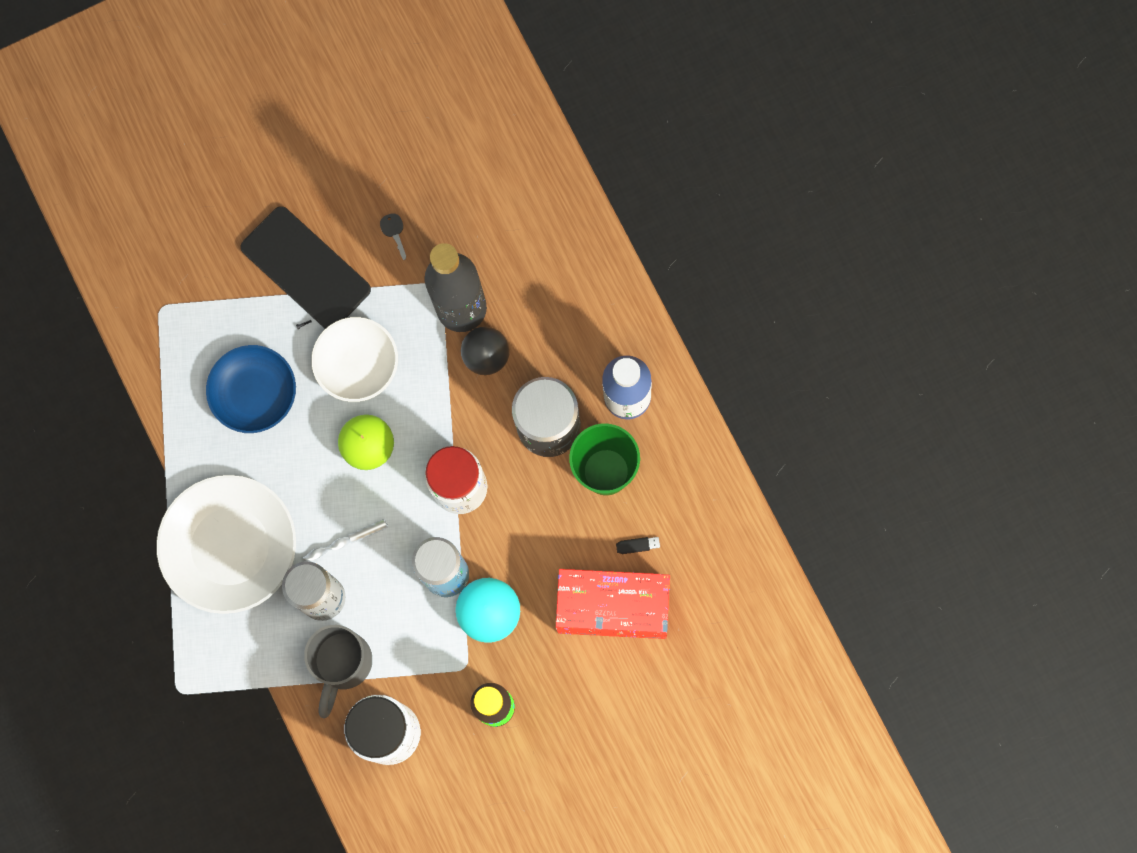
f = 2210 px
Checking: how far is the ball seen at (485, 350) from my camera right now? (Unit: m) Roughly 2.54m
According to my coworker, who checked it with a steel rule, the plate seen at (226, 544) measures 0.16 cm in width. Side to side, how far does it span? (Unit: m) About 0.16m, going by the photo. Is 0.16 cm a typo?
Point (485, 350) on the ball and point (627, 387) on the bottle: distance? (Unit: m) Roughly 0.19m
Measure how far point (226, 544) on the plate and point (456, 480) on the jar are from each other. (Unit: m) Roughly 0.3m
